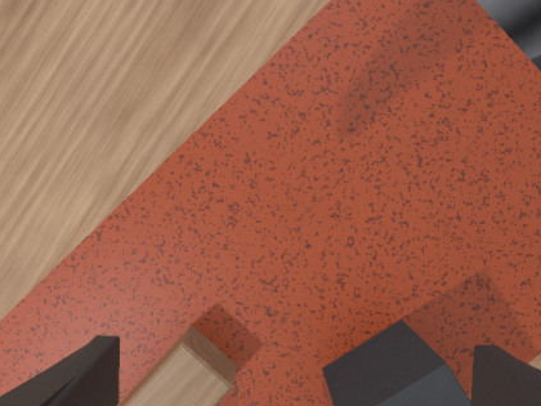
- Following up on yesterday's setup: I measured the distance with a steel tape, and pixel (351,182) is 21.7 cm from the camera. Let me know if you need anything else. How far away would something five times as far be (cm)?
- 108.5 cm
